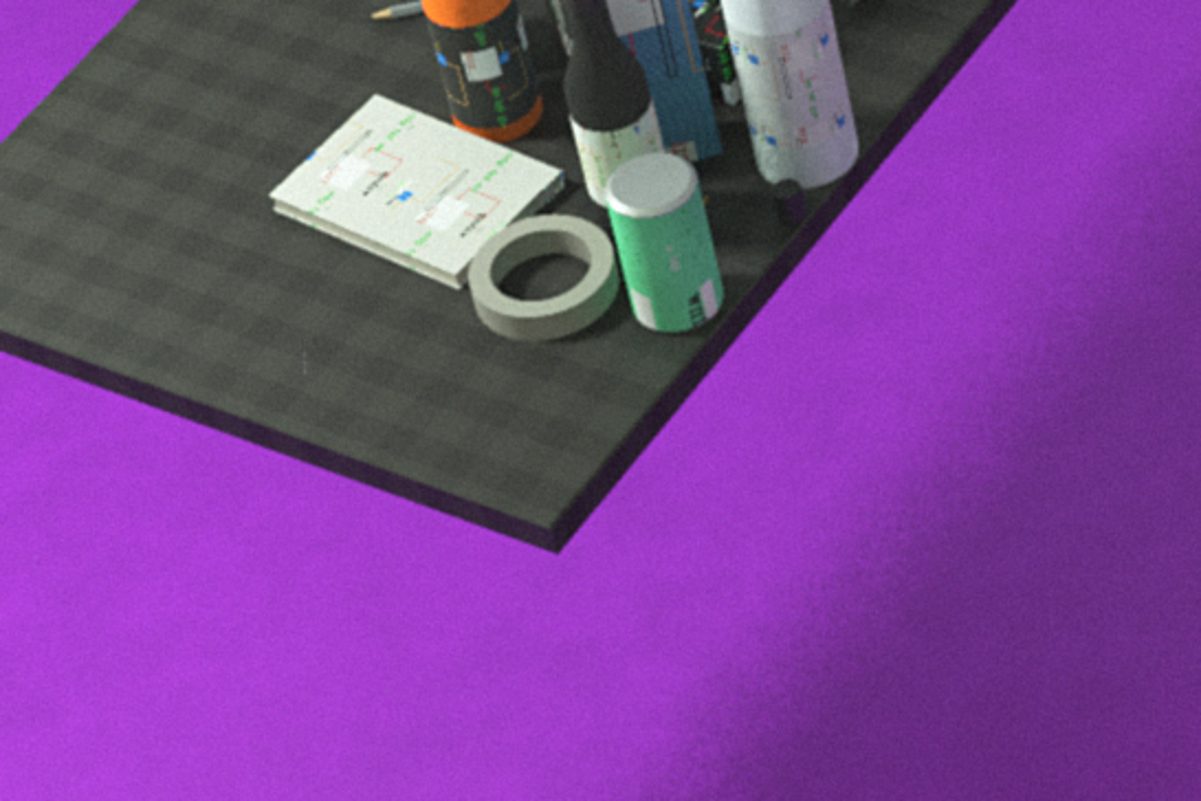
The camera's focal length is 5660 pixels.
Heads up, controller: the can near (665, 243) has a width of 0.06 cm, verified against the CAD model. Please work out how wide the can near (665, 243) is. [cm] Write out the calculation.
0.06 cm can't be right, so I'll go by the picture.
Distance from the camera ≈ 402.9 cm
Edges: (621, 252), (709, 231)
Apparent size = sqrt((709 - 621)^2 + (252 - 231)^2) = 90 px
Real size = distance from the camera * apparent size / focal length = 402.9 * 90 / 5660 = 6.4 cm
